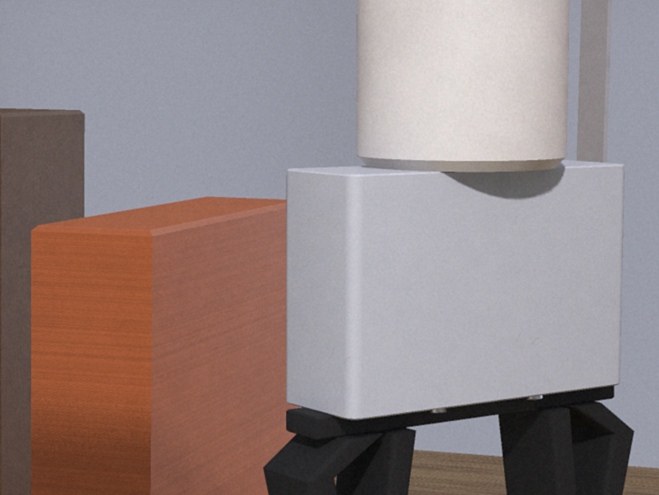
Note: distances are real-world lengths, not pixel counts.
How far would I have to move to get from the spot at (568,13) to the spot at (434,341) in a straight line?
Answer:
95mm
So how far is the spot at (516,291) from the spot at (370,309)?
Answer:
49mm
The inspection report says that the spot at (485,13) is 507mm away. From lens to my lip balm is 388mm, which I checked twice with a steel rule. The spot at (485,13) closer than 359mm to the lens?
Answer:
no
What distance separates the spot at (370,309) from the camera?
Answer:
505mm
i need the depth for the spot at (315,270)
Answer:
514mm
